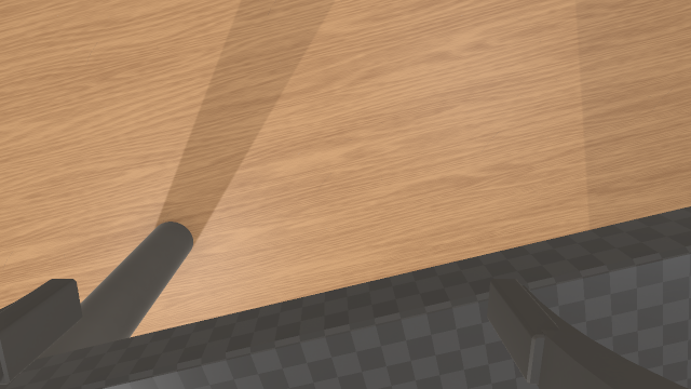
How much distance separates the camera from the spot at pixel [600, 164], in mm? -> Approximately 919 mm.
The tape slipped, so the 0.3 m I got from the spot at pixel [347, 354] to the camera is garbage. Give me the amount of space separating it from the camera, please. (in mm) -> Approximately 157 mm.
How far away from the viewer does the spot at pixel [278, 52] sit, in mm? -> Approximately 822 mm.
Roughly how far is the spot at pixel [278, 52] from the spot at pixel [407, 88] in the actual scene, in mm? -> Approximately 266 mm.
